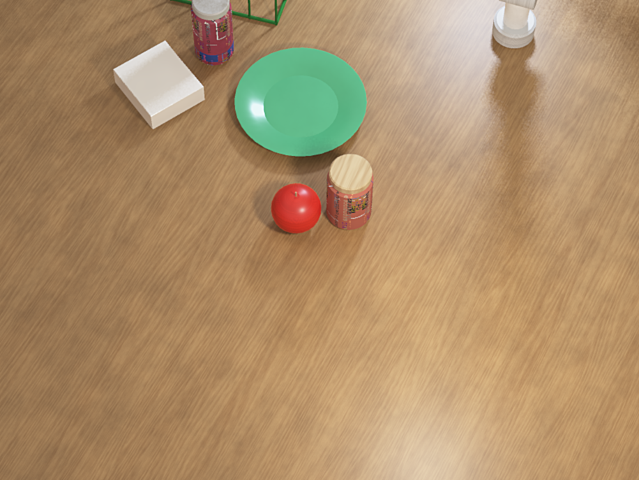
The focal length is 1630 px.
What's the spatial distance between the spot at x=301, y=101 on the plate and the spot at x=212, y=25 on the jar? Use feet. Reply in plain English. roughly 0.6 feet
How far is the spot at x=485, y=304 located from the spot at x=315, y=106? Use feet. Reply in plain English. That's roughly 1.4 feet.
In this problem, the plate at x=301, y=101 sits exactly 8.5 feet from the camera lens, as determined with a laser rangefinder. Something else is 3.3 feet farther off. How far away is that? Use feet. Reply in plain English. It works out to 11.8 feet.
